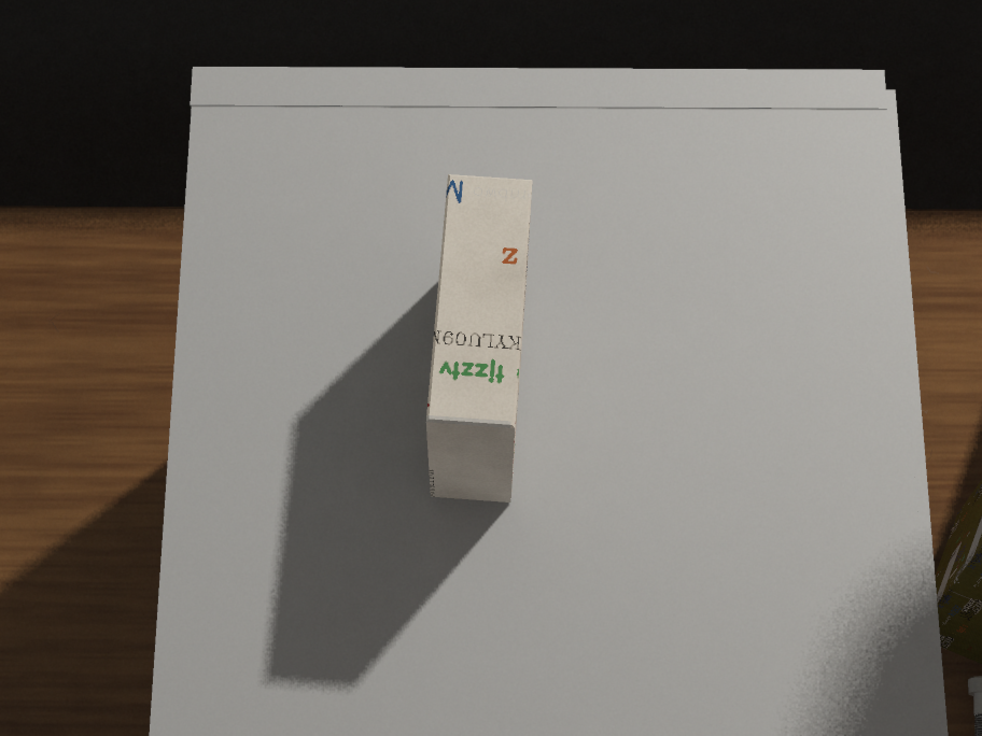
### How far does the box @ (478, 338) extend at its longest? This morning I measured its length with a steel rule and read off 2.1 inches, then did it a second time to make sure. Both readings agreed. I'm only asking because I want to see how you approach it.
2.1 inches

